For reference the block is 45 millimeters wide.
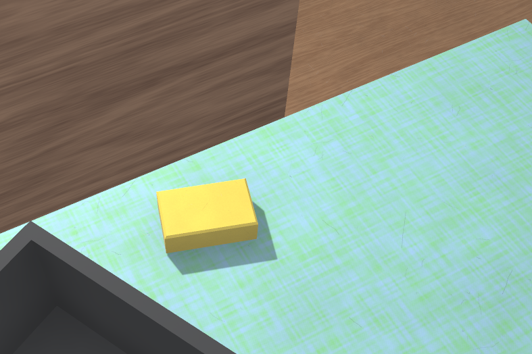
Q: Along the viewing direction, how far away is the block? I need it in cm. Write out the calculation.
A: Real span = 4.5 cm, as given
Endpoints: (203, 184), (212, 245)
Span in pixels = √((212 - 203)² + (245 - 184)²) = 62 px
Focal length ≈ 710 px
Distance = focal length × real span / span in pixels = 710 × 4.5 / 62 = 51.5 cm
